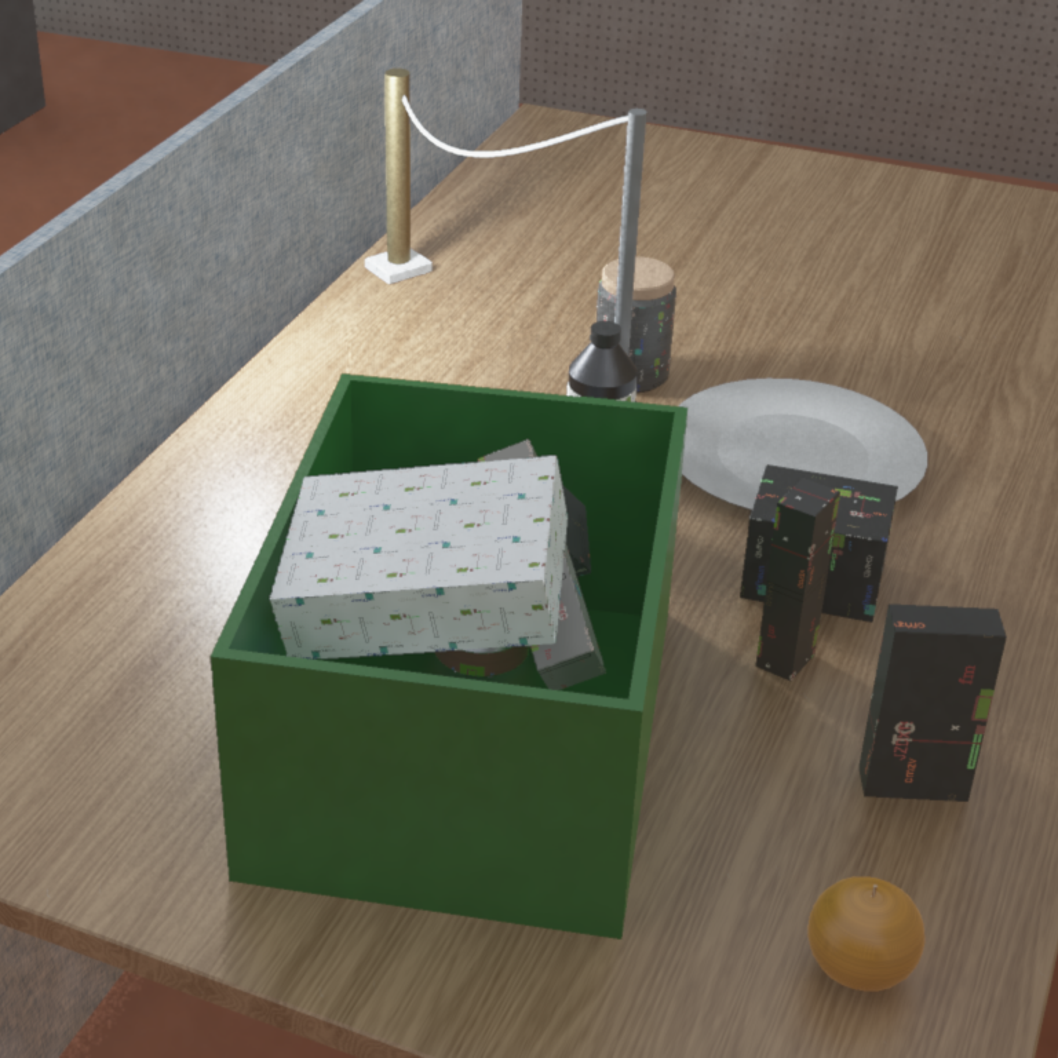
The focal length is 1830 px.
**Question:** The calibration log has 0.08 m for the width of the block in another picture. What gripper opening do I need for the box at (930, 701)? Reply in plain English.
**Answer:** 0.09 m wide.

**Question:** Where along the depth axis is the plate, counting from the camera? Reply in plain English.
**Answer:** About 1.91 m from the camera.

